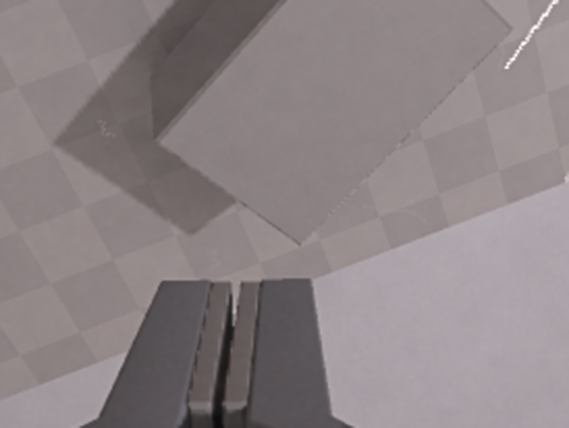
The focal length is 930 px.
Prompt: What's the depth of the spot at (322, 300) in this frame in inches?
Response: Roughly 9.5 inches.

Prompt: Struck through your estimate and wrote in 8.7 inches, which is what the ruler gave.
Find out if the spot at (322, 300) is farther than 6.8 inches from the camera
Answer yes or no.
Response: Yes.

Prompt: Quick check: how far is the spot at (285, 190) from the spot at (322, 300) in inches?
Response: Roughly 2.3 inches.

